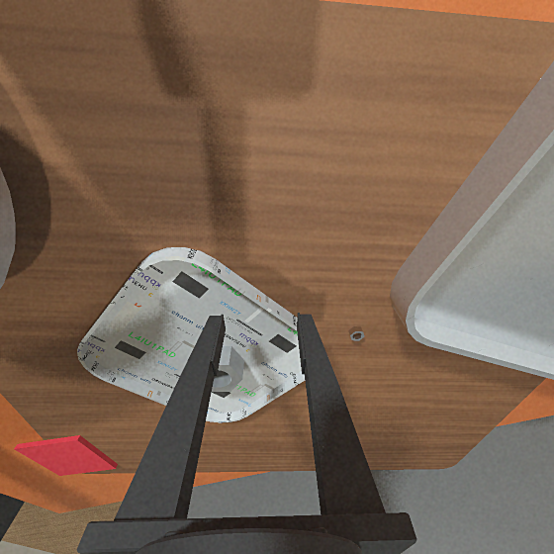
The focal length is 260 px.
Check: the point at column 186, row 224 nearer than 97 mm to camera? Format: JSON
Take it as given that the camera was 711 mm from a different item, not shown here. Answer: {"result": false}
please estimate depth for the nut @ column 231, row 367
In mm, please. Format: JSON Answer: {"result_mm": 182}
